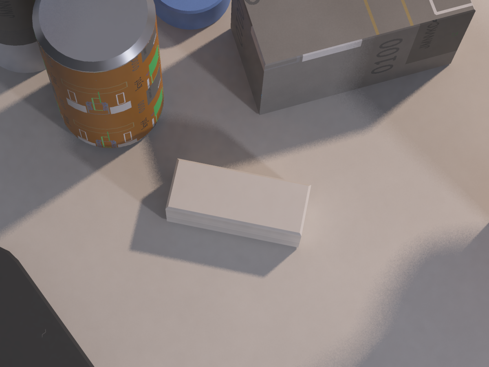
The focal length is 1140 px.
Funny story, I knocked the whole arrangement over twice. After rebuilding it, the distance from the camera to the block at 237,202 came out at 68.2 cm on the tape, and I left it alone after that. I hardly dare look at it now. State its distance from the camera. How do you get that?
Distance from the camera = 68.2 cm (as stated)
Answer: 68.2 cm
